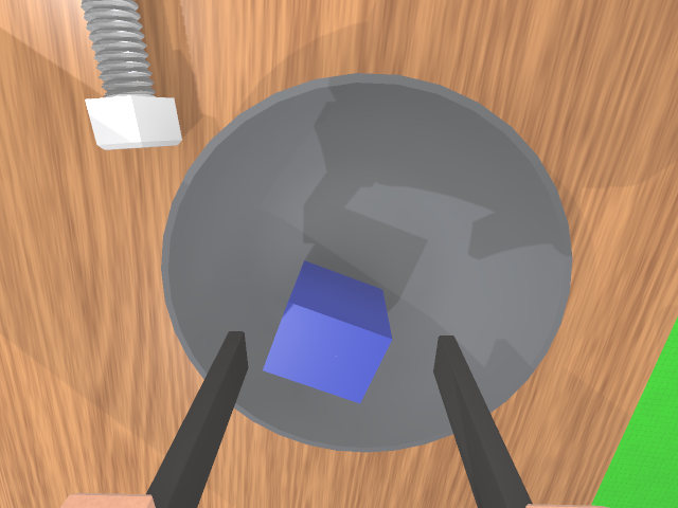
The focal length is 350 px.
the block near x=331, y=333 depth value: 138 mm
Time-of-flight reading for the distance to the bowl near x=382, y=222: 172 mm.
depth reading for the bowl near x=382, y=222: 172 mm
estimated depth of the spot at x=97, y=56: 136 mm
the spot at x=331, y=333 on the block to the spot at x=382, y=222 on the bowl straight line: 62 mm
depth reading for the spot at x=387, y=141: 150 mm
